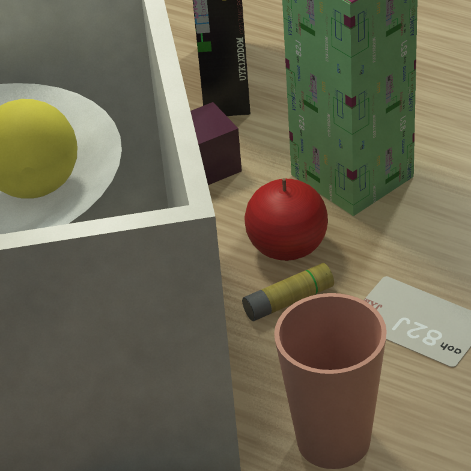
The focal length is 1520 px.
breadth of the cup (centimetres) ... 6
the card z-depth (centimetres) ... 105.4
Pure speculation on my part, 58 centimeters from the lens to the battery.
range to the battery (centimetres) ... 105.8
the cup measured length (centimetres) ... 11.4
